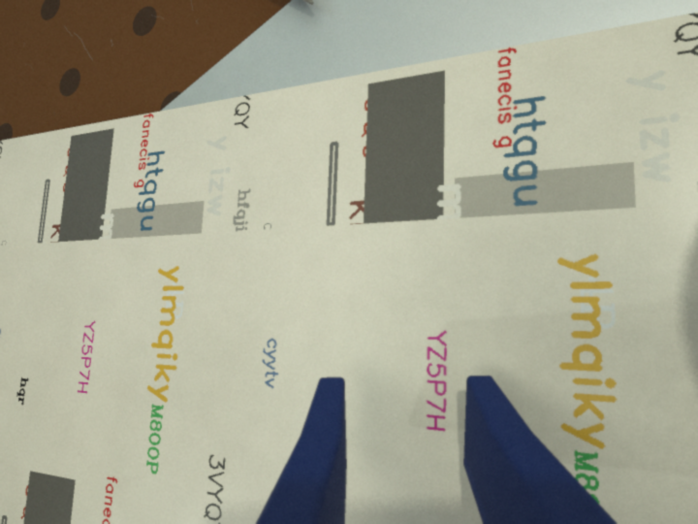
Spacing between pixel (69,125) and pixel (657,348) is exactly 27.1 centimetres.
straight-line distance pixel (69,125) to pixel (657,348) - 27.1 centimetres.
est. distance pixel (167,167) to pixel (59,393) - 11.1 centimetres.
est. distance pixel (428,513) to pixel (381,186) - 10.7 centimetres.
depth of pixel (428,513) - 16.1 centimetres.
